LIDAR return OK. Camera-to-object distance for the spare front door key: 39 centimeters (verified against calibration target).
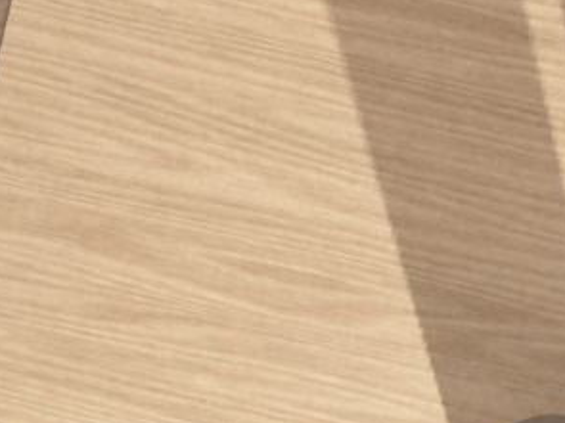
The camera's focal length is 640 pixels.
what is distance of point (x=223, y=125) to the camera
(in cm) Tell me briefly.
Around 27.6 centimeters.
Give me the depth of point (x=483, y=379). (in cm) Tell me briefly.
Its depth is about 25.4 centimeters.
